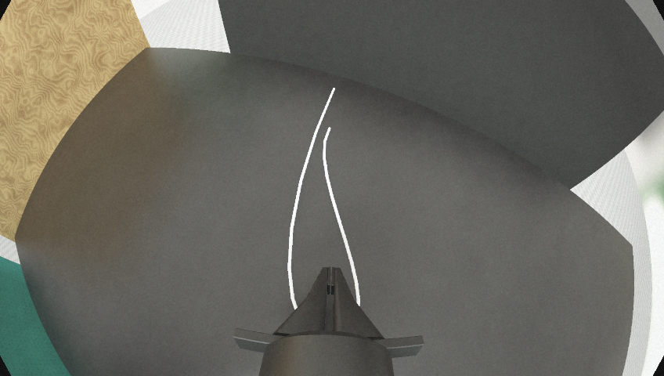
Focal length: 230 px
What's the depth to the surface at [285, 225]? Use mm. 221 millimeters
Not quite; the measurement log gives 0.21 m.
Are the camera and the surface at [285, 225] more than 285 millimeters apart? no
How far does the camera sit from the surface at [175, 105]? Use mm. 278 millimeters
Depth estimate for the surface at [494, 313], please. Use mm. 174 millimeters
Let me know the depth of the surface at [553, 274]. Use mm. 190 millimeters
